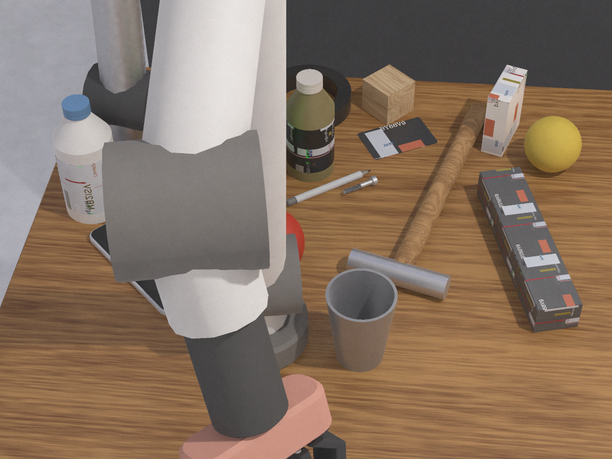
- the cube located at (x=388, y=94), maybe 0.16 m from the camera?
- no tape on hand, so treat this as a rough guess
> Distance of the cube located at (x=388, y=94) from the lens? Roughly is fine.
1.39 m.
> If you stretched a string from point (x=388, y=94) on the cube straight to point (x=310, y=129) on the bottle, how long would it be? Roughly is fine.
0.15 m.
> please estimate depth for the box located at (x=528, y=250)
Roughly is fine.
1.22 m.
